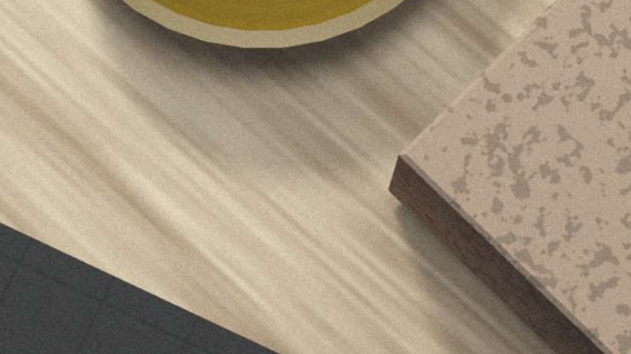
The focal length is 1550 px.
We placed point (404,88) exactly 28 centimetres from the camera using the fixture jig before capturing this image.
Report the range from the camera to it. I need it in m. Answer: 0.28 meters
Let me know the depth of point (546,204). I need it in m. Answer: 0.242 meters
